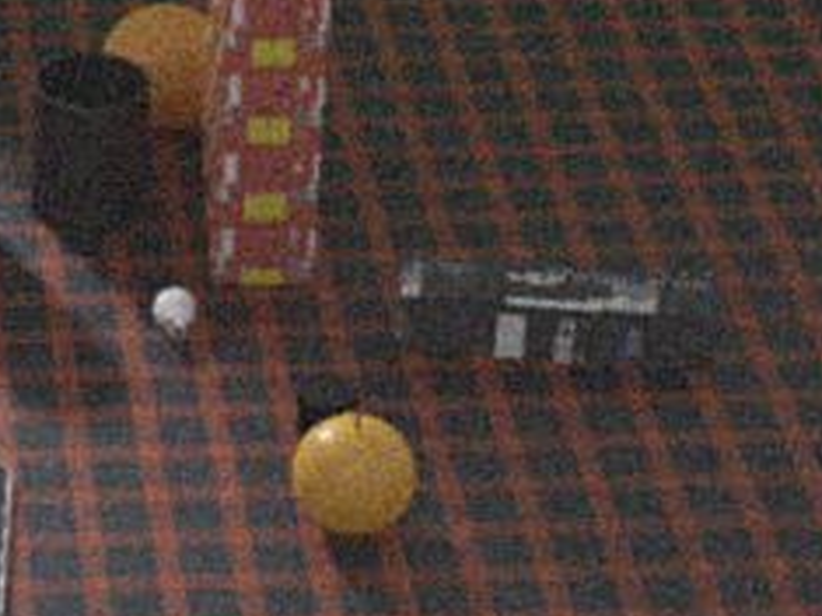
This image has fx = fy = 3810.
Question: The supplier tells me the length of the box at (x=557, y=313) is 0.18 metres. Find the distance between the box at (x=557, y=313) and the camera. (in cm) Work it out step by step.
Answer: True size = 18.0 cm, as given
Endpoints: (399, 300), (720, 325)
Apparent size = √((720 − 399)² + (325 − 300)²) = 322 px
Distance from the camera = focal length × true size ÷ apparent size = 3810 × 18.0 ÷ 322 = 213.0 cm
